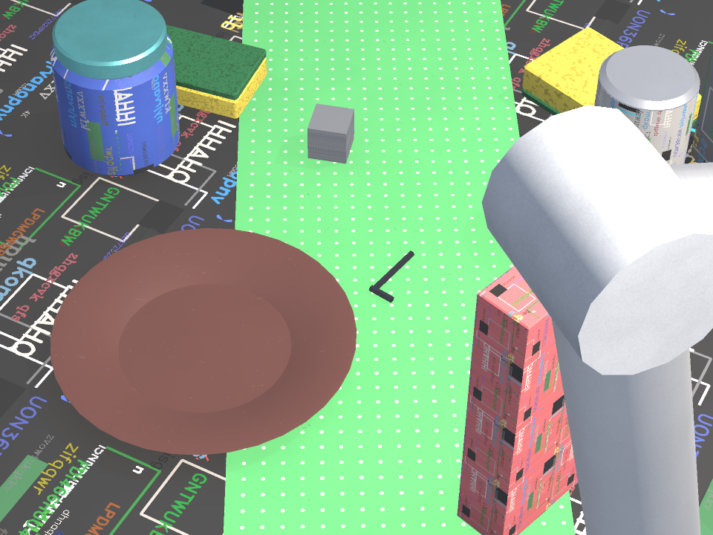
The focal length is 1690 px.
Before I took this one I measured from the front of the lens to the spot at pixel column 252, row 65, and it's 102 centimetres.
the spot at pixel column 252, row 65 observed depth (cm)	102
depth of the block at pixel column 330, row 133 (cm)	97
